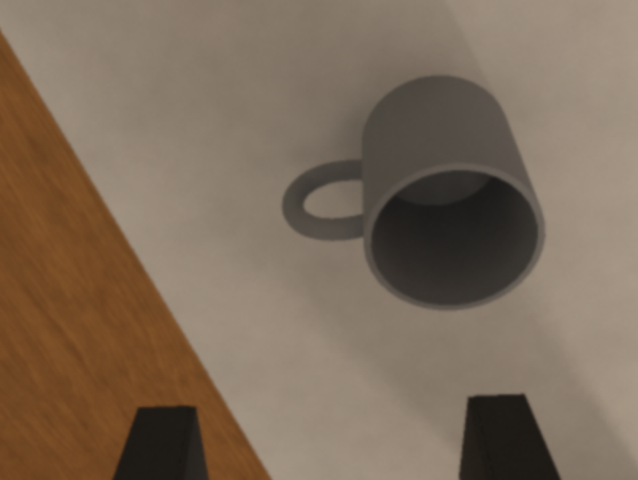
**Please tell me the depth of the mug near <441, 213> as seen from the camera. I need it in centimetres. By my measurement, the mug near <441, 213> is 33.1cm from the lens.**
You said it's 33.1cm.

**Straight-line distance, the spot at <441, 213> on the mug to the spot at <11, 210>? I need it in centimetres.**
Straight line: 82.8cm.

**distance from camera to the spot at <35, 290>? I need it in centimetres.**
109.4cm.

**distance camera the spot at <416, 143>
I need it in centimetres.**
It's 26.2cm away.

